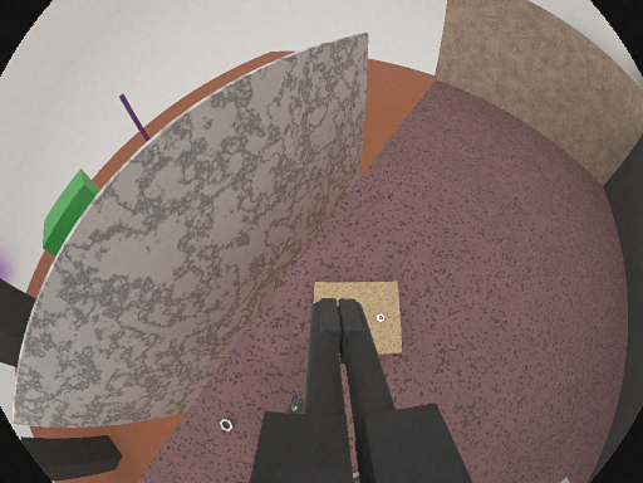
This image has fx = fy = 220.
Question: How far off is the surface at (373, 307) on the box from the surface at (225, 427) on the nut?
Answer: Between the surface at (225, 427) on the nut and the surface at (373, 307) on the box, the distance is 29.2 cm.

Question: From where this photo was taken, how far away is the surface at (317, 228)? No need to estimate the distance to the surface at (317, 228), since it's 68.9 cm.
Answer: The distance between the lens and the surface at (317, 228) is 68.9 cm.

